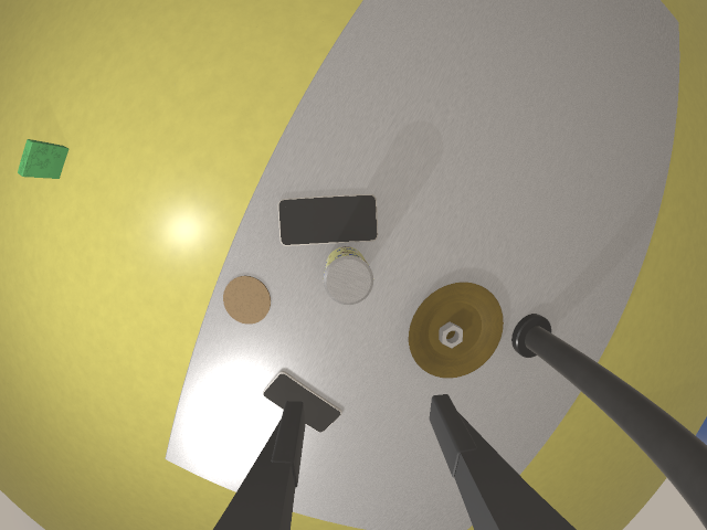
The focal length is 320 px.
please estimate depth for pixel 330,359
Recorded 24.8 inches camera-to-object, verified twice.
24.8 inches

